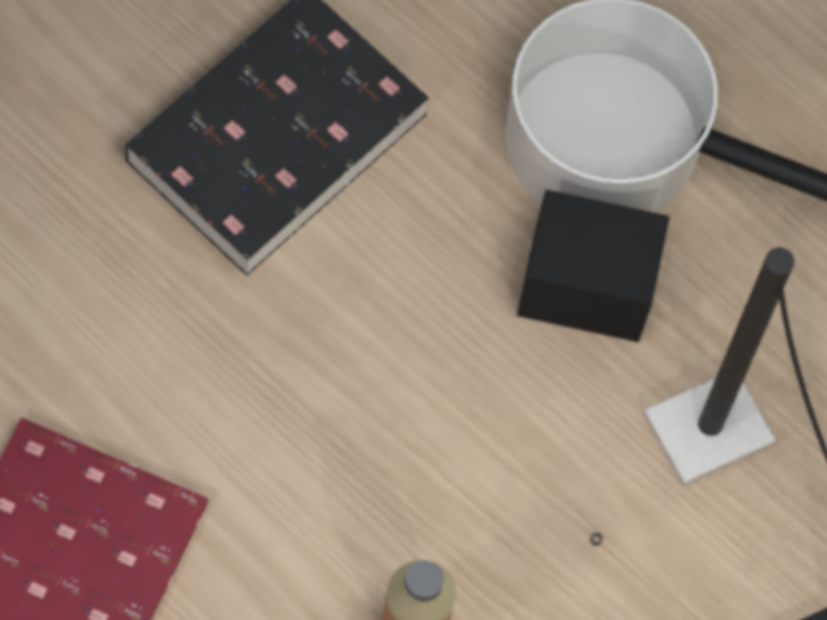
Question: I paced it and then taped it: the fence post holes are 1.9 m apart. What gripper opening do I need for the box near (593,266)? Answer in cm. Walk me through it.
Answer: Distance ≈ 278.3 cm
Edge pixels: (531, 252), (656, 279)
Span in pixels = √((656 − 531)² + (279 − 252)²) = 128 px
Focal length ≈ 3410 px
Real span = distance × span in pixels ÷ focal length = 278.3 × 128 ÷ 3410 = 10.4 cm
